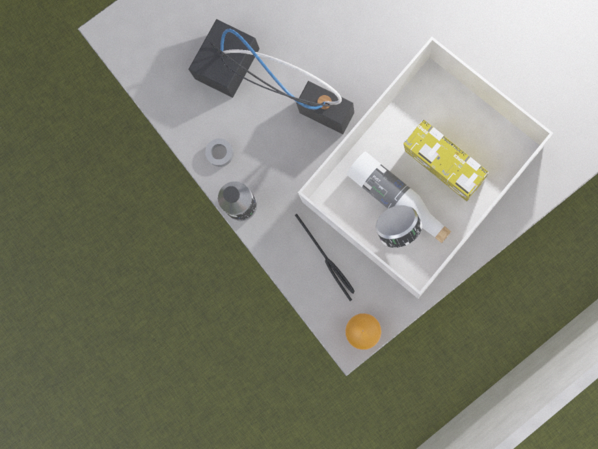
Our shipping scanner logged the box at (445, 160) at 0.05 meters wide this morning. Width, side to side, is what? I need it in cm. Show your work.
Real span ≈ 5.0 cm (from the question)
No estimate is needed, so the answer is 5.0 cm.
